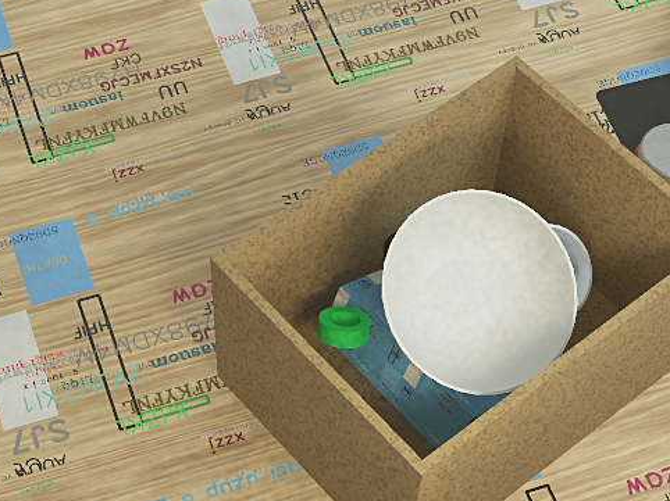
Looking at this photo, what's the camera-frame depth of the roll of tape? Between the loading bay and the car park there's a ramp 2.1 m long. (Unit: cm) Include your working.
Real size ≈ 5.2 cm
Opposite edges: (319, 327), (370, 327)
Apparent size = 370 − 319 = 51 px
Focal length ≈ 1630 px
Distance = focal length × real size / apparent size = 1630 × 5.2 / 51 = 166.2 cm
